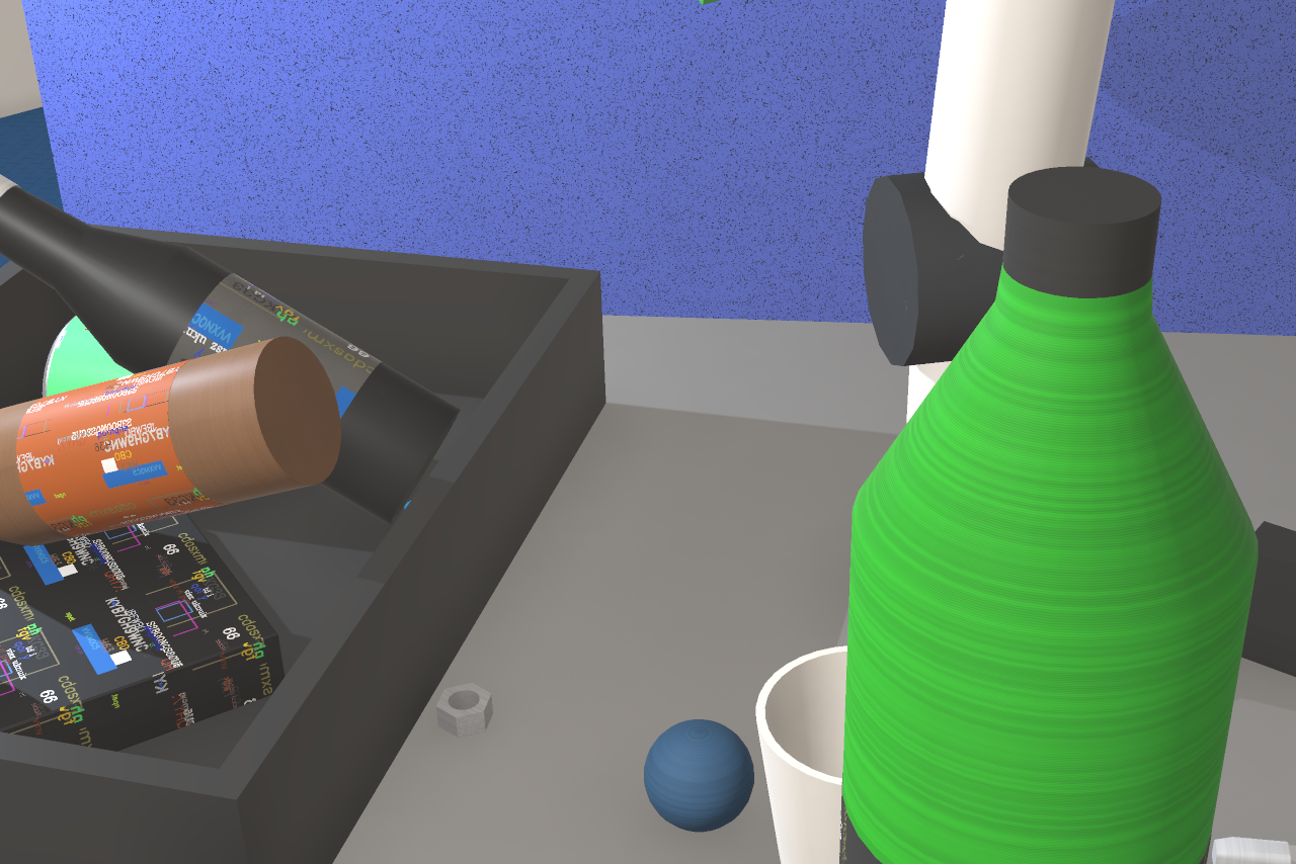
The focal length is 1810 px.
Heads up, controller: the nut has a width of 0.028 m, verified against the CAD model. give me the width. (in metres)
0.028 m.
